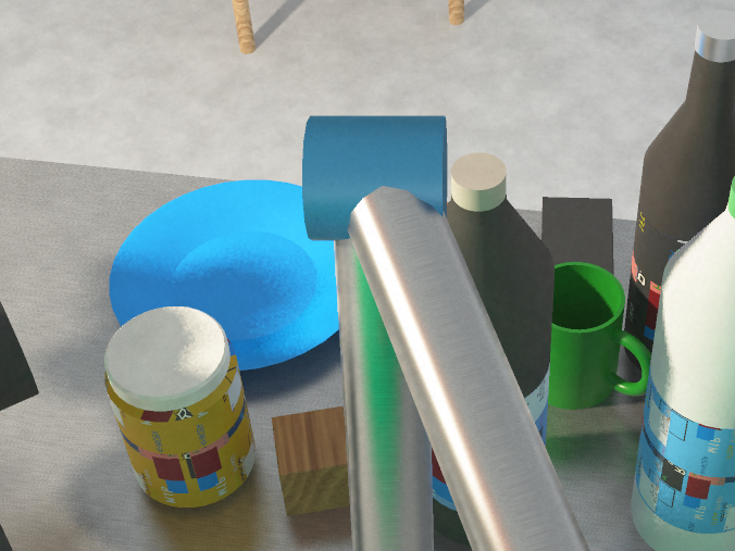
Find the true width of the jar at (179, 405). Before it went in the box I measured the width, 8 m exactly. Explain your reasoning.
8 m can't be right, so I'll go by the picture.
Depth ≈ 92.3 cm
Opposite edges: (120, 427), (241, 386)
Size in the image = √((241 - 120)² + (427 - 386)²) = 128 px
Focal length ≈ 1380 px
Actual size = depth · size in the image / focal length = 92.3 · 128 / 1380 = 8.6 cm
